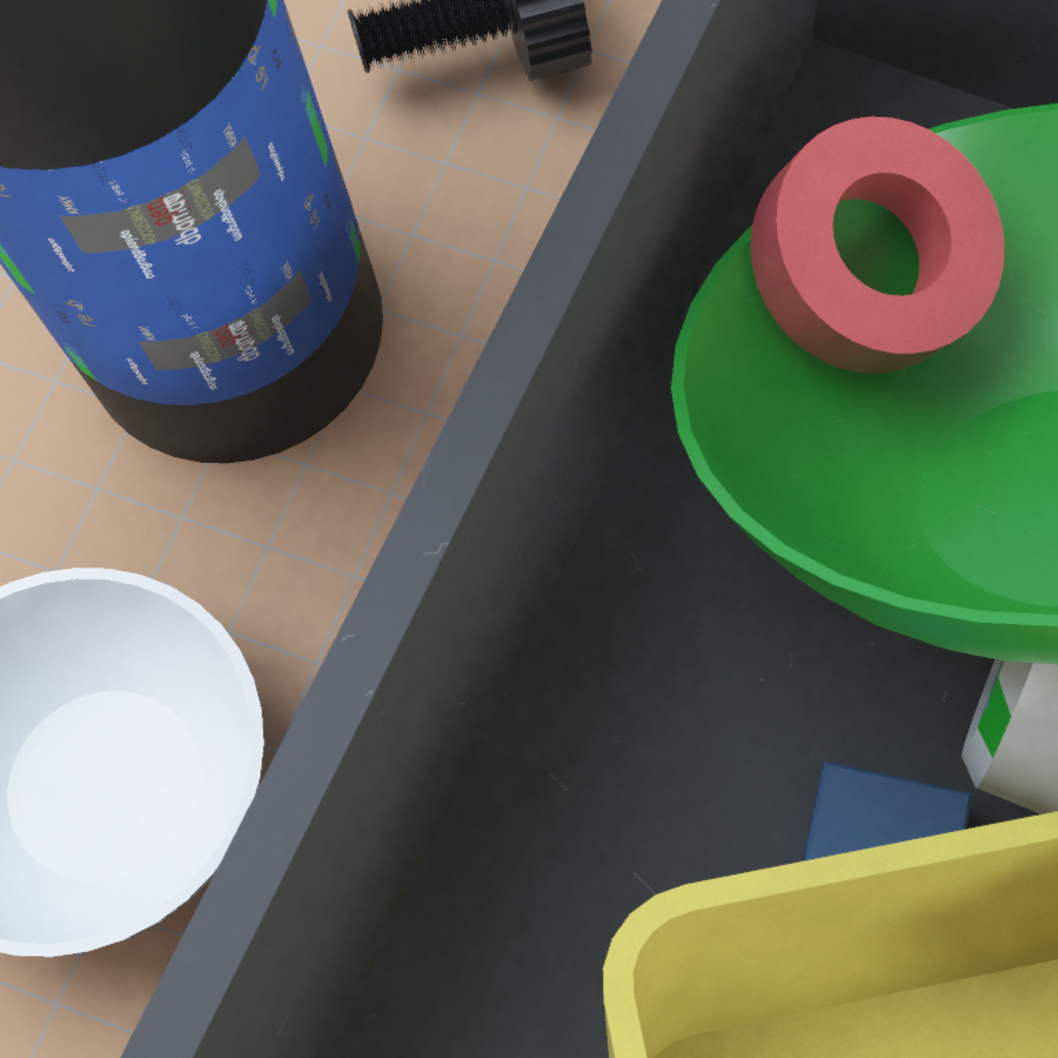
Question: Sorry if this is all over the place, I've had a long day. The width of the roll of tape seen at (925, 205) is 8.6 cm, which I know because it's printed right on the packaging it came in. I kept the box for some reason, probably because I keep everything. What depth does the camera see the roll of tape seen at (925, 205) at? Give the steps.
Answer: Actual size = 8.6 cm (as stated)
Edge pixels: (789, 336), (966, 158)
Apparent size = sqrt((966 - 789)^2 + (336 - 158)^2) = 251 px
Focal length ≈ 1810 px
Depth = focal length * actual size / apparent size = 1810 * 8.6 / 251 = 62.0 cm
